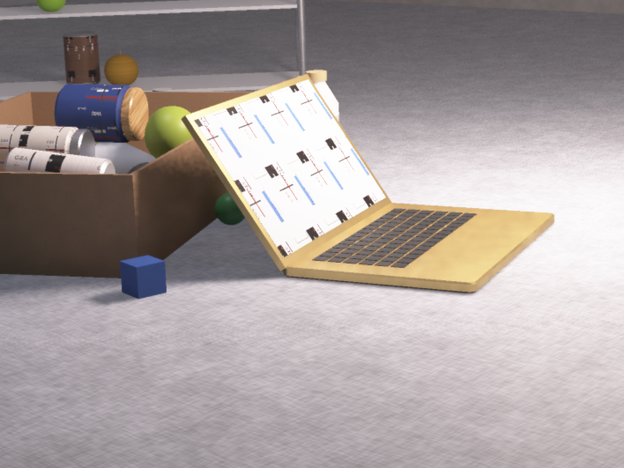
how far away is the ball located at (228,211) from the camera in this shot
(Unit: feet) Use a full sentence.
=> The scene depth at the ball located at (228,211) is 6.1 ft.
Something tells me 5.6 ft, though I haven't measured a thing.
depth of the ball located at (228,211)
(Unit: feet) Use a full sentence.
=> The depth of the ball located at (228,211) is 6.1 ft.
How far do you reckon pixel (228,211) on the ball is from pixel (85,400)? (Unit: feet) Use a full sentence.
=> A straight line from pixel (228,211) on the ball to pixel (85,400) would be 2 ft long.
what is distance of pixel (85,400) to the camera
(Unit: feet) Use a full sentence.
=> The camera is separated from pixel (85,400) by 4.2 ft.
